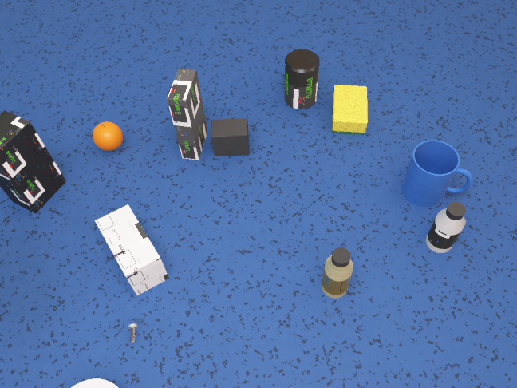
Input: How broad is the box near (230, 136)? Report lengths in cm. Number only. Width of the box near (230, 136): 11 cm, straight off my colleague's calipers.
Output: 11
